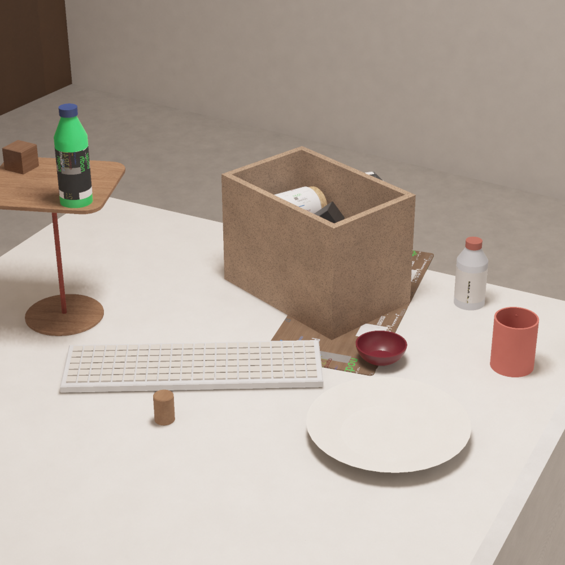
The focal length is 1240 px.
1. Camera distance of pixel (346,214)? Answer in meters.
Around 2.34 metres
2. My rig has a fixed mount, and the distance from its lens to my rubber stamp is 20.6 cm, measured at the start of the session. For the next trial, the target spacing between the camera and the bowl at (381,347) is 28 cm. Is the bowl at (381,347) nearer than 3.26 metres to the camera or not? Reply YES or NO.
YES
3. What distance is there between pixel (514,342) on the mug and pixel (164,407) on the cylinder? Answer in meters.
Around 0.59 metres
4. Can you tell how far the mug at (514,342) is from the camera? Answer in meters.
Around 2.06 metres
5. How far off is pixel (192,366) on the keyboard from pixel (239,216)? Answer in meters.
Around 0.33 metres
